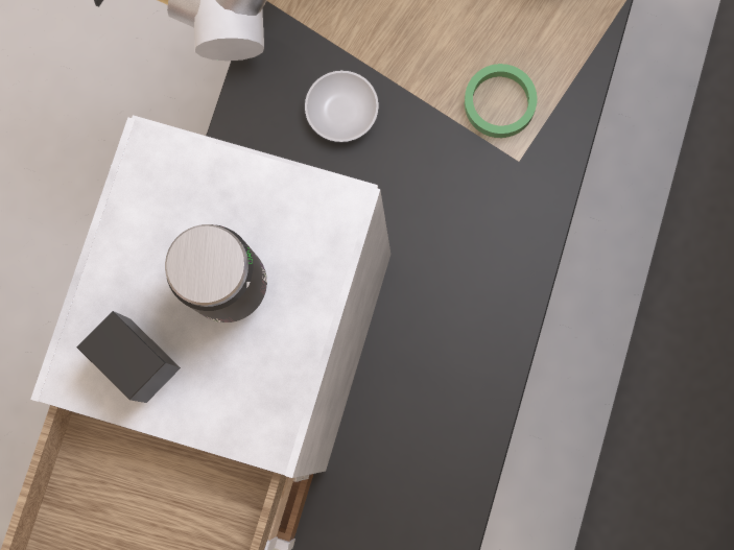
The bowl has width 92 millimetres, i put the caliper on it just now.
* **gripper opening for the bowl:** 92 millimetres.
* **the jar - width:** 71 millimetres.
